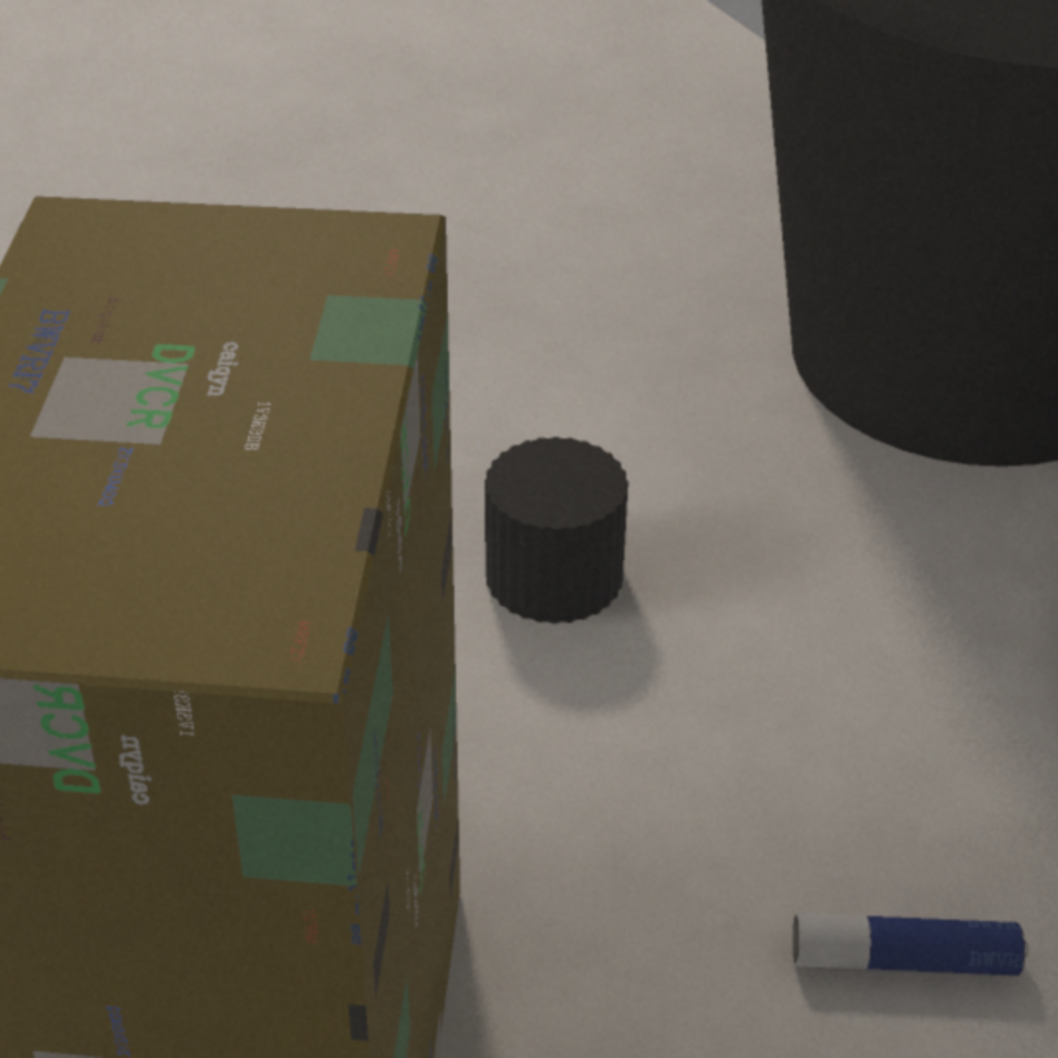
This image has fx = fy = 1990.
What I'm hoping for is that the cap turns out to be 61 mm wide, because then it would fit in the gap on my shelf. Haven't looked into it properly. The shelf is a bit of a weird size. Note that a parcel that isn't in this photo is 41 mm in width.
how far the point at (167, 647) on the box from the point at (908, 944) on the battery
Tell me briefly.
Around 210 mm.
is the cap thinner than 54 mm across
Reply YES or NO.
YES.
